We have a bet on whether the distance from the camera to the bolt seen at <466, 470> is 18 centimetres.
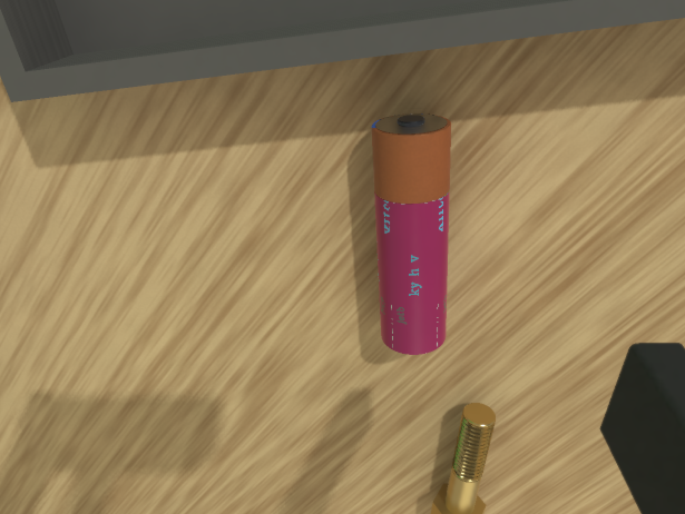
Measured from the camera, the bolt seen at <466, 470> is 20 centimetres away.
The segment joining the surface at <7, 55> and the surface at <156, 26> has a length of 4 centimetres.
